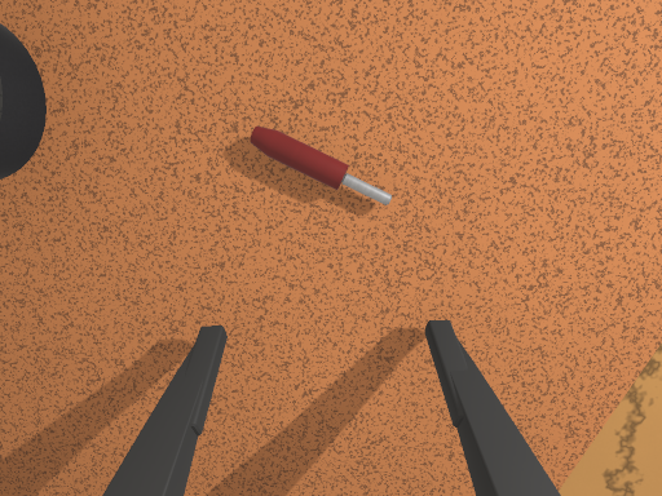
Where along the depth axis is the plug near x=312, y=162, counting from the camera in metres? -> about 0.105 meters
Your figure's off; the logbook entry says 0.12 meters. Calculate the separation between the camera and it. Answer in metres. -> 0.12 meters
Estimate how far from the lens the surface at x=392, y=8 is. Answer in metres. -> about 0.12 meters
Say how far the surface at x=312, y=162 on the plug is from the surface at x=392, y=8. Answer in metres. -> about 0.065 meters
